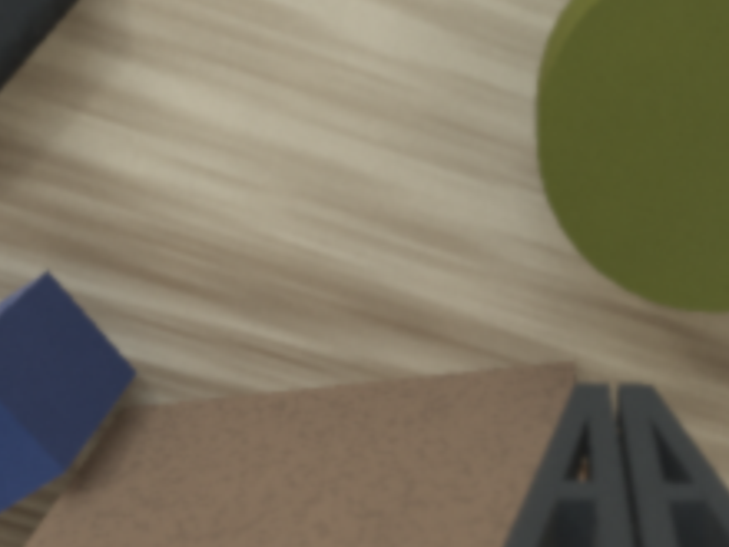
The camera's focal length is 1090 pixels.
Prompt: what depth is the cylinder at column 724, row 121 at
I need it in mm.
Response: 139

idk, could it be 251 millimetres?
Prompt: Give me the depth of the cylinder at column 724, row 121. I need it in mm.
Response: 139

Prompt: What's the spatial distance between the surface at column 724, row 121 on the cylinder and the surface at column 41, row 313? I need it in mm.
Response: 108

